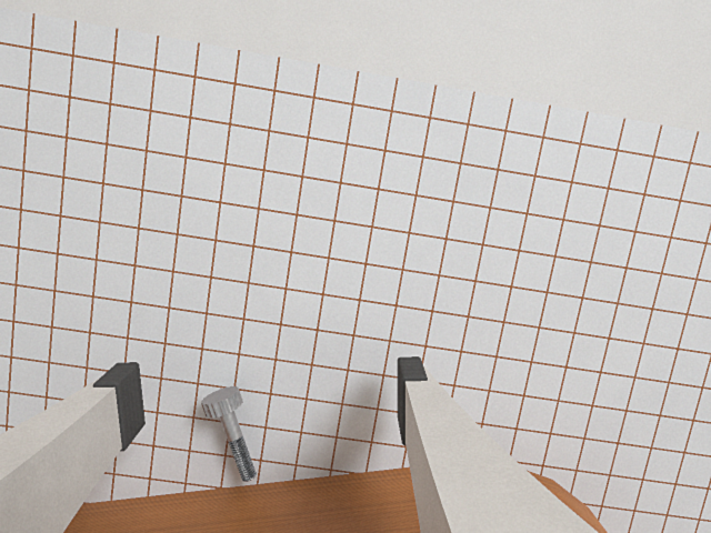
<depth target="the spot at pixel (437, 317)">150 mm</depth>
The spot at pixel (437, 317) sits 150 mm from the camera.
